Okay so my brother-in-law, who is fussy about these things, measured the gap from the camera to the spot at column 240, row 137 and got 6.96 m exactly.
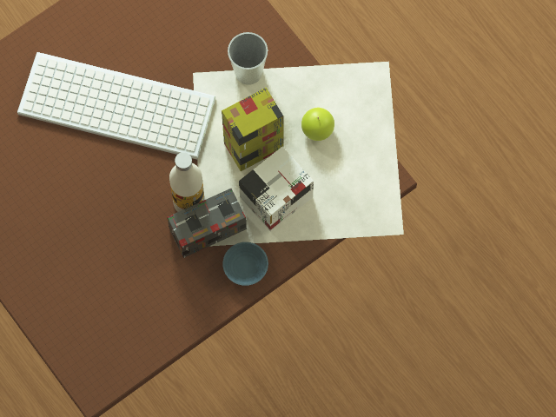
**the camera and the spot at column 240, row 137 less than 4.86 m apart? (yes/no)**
No.

